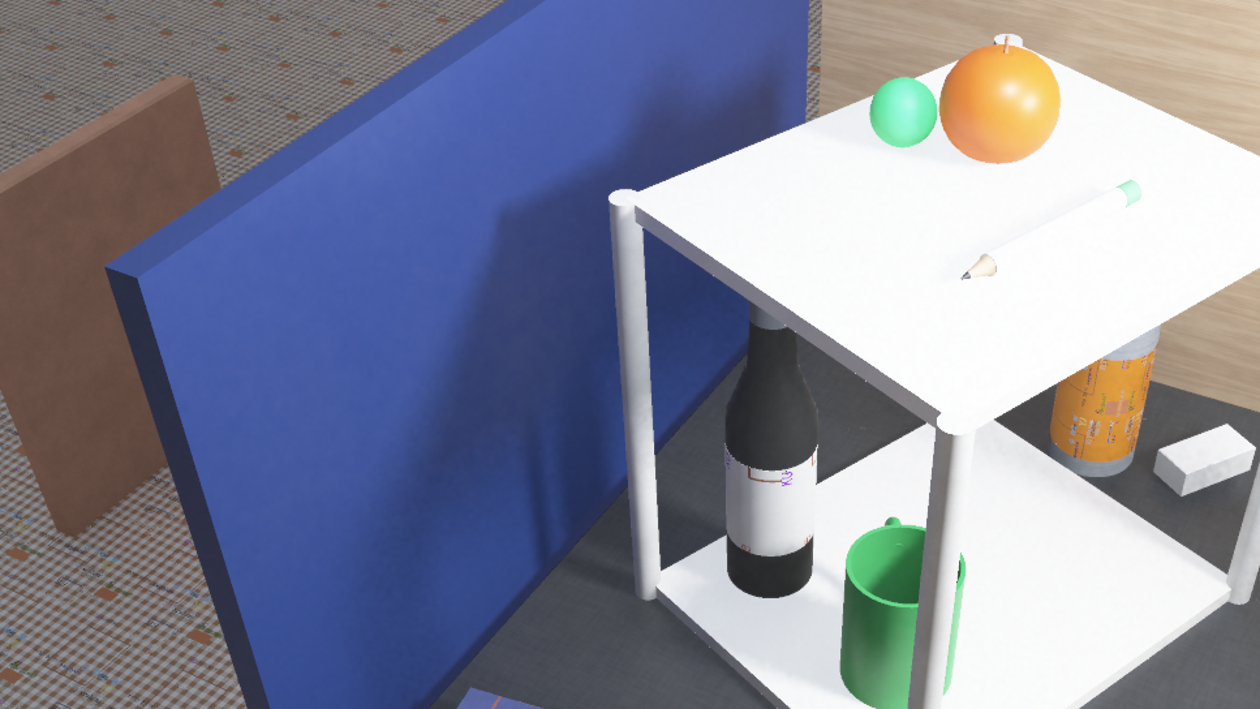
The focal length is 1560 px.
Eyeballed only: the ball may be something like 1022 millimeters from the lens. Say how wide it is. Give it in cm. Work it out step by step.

Distance ≈ 90.2 cm
Edges: (879, 136), (927, 88)
Size in the image = √((927 − 879)² + (136 − 88)²) = 68 px
True size = distance × size in the image / focal length = 90.2 × 68 / 1560 = 3.9 cm
